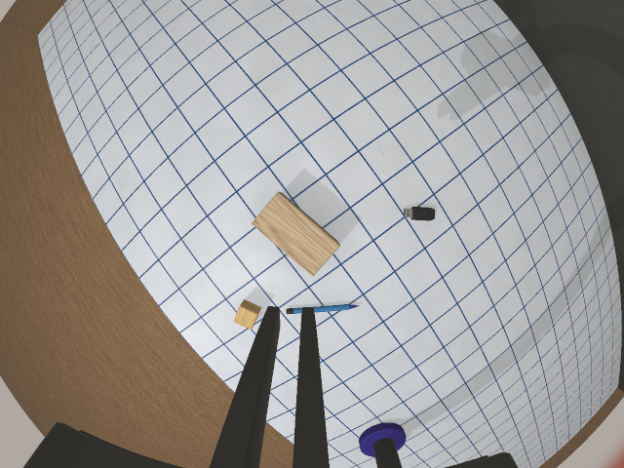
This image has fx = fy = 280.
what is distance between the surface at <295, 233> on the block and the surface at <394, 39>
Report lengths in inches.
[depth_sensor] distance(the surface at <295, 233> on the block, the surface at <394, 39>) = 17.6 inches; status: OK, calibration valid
17.6
